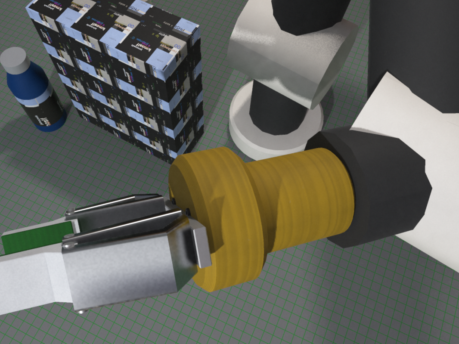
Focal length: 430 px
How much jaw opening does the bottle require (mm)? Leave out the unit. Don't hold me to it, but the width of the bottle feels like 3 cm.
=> 46
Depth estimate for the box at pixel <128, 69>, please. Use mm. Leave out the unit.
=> 426
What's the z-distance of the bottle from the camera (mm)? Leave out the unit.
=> 523
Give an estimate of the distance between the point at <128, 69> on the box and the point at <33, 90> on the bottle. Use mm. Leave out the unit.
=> 164
